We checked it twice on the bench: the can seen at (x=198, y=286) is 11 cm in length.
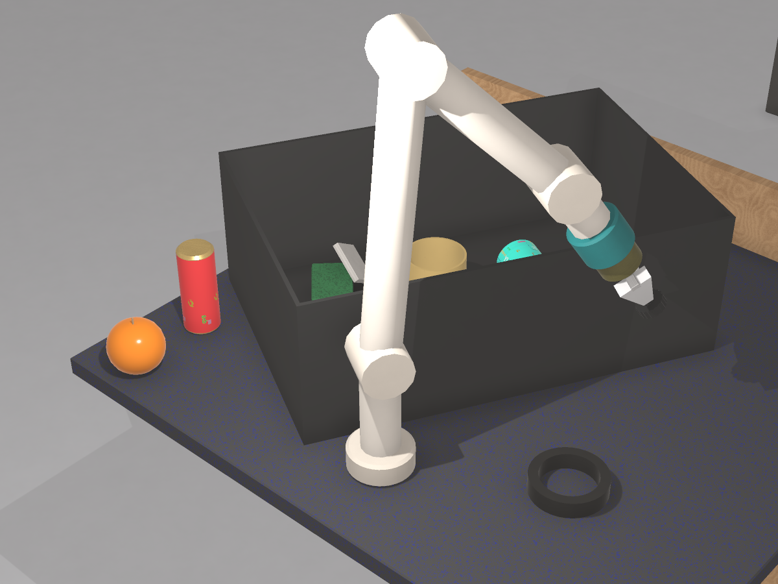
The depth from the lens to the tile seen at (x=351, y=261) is 159 cm.
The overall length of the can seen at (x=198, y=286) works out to 11 cm.
